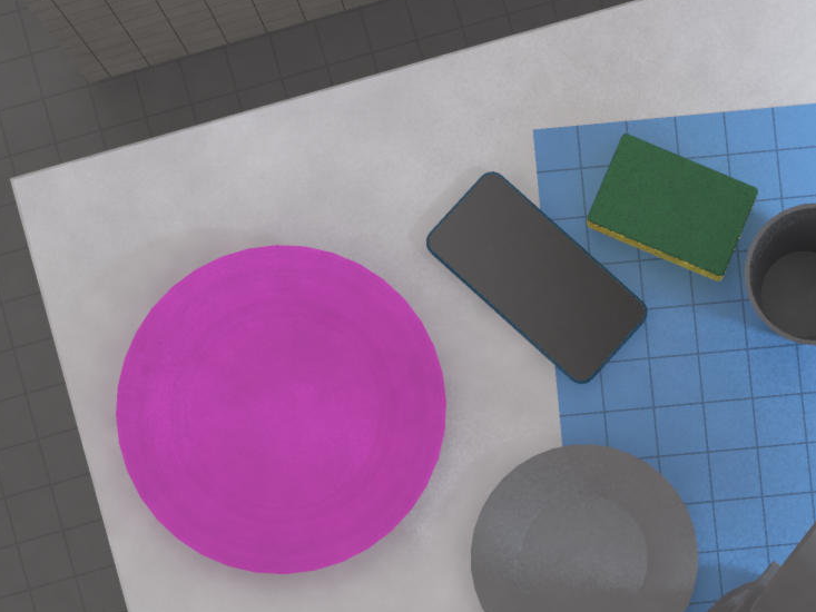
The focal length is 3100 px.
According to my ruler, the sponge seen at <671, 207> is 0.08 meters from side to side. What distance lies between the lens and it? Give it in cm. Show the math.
Physical span = 8.0 cm (from the question)
Endpoints: (652, 253), (691, 160)
Apparent span = √((691 - 652)² + (253 - 160)²) = 101 px
Distance from the camera = focal length · physical span / apparent span = 3100 · 8.0 / 101 = 245.5 cm
